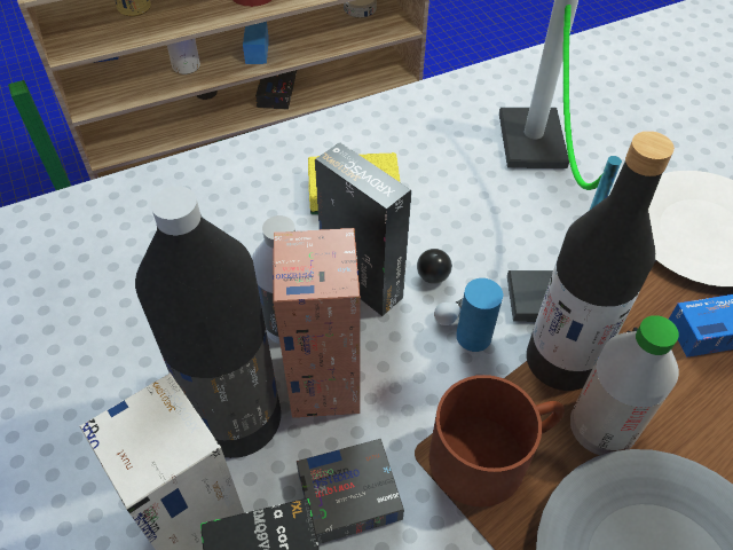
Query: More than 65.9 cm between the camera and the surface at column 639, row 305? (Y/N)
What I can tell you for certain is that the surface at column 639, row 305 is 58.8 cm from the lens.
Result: N
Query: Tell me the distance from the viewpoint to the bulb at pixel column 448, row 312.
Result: 56.3 cm.
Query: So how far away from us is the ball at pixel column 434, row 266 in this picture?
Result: It's 58 cm away.
